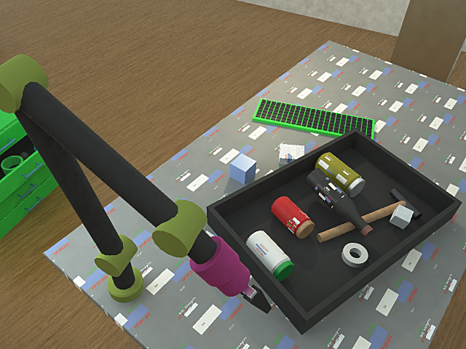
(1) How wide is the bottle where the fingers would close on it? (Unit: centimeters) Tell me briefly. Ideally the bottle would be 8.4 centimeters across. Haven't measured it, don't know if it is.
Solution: Close to 5.7 centimetres.
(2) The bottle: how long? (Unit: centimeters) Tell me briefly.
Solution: Around 23.1 centimetres, longest side.
